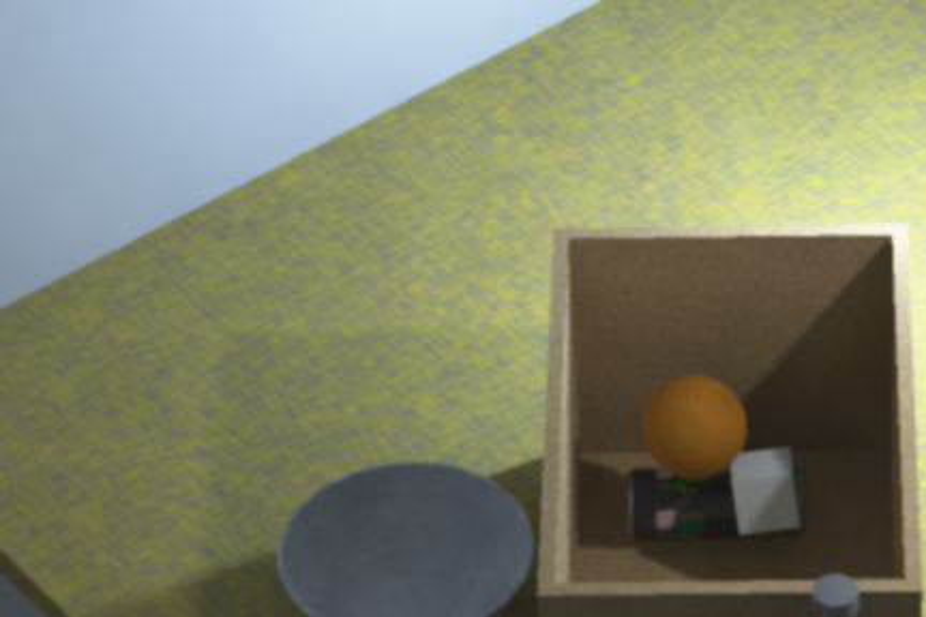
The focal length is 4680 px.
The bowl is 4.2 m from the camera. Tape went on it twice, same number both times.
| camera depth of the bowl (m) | 4.2 |
